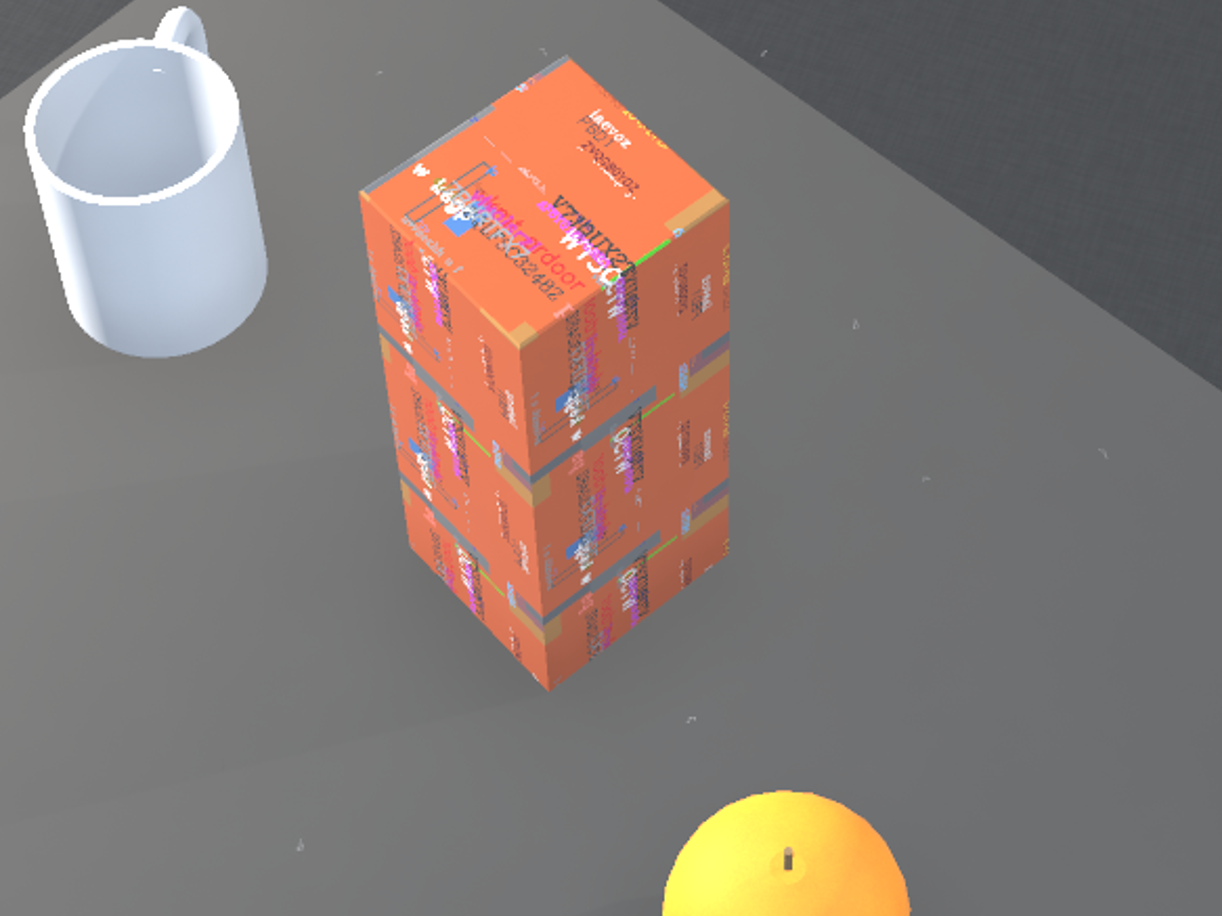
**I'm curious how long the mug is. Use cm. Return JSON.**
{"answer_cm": 10.6}

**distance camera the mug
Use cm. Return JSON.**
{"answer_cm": 109.9}

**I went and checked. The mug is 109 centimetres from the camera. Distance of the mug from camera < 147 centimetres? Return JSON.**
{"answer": true}

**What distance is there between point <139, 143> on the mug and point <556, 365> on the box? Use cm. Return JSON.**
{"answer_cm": 27.2}

